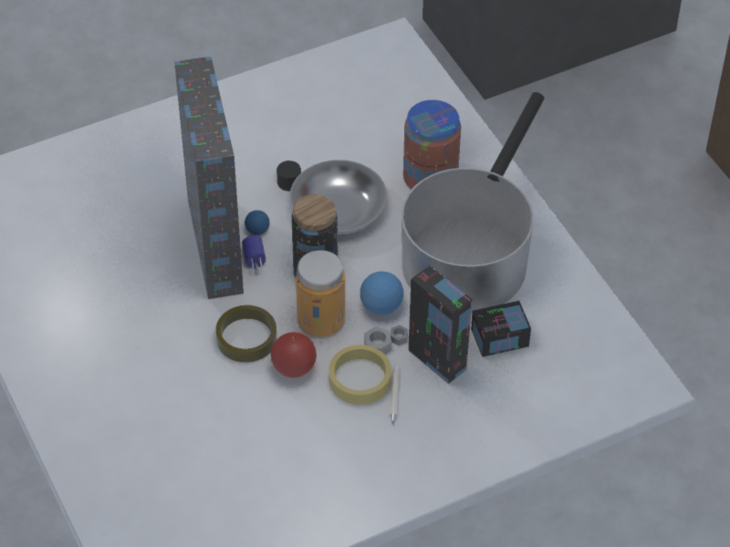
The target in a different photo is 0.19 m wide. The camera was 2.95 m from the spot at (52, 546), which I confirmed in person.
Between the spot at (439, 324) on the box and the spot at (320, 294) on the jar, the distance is 0.15 m.
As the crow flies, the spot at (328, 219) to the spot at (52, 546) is 0.93 m.
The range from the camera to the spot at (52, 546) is 2.95 m.
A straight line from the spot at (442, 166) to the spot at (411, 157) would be 0.04 m long.
